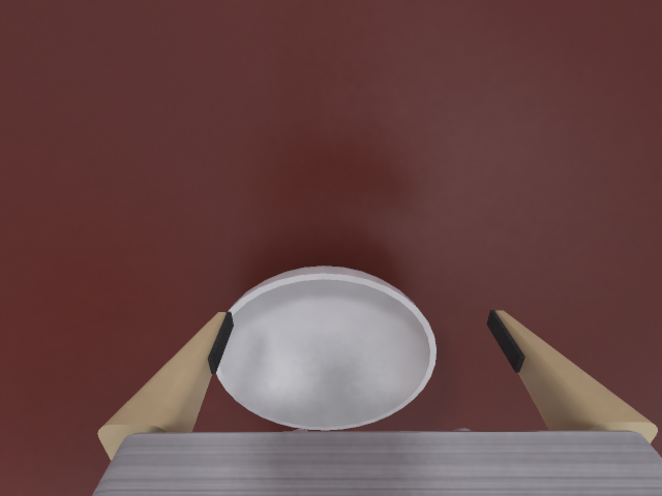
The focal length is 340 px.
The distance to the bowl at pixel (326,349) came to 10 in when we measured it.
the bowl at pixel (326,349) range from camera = 10 in.
